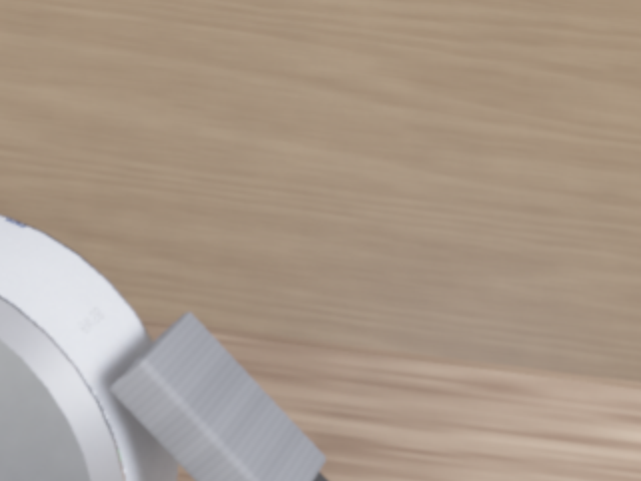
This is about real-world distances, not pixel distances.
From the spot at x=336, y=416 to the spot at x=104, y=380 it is 138 mm.
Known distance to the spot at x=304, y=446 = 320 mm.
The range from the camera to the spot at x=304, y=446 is 320 mm.
